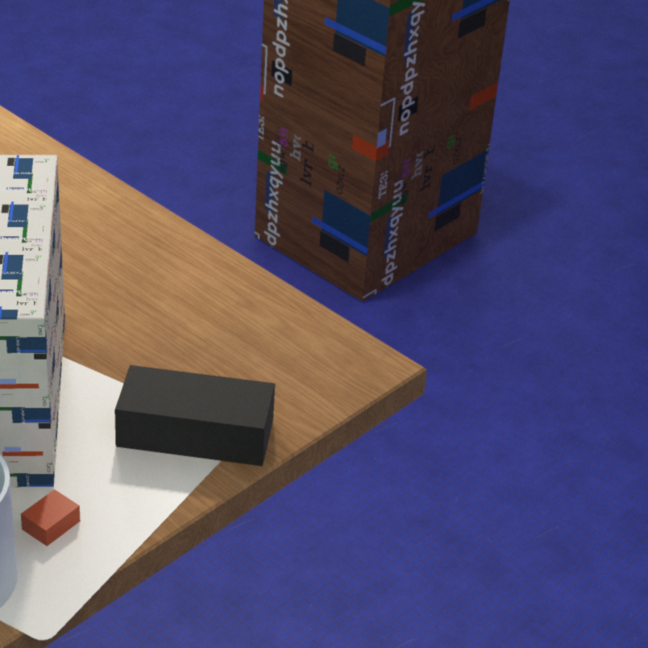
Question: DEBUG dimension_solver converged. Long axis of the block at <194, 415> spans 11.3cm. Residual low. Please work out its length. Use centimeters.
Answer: 11.3

